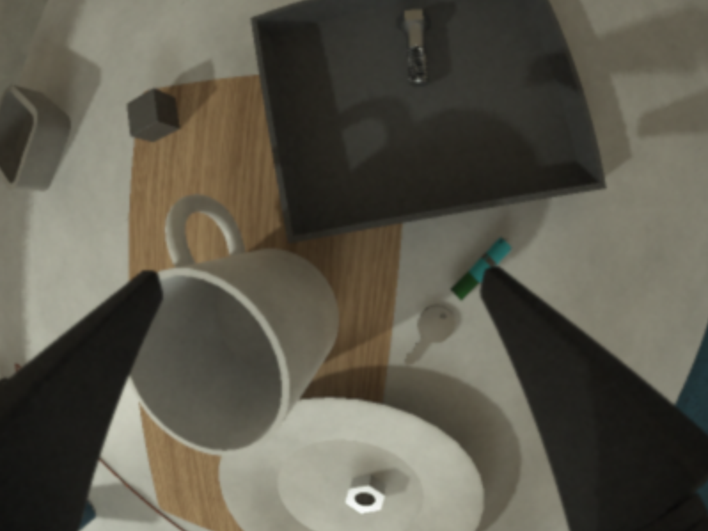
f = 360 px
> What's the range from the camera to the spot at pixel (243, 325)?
about 23.8 centimeters
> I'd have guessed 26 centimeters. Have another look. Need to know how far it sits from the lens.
about 23.8 centimeters
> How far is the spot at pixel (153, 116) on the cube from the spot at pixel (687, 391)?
about 144.9 centimeters
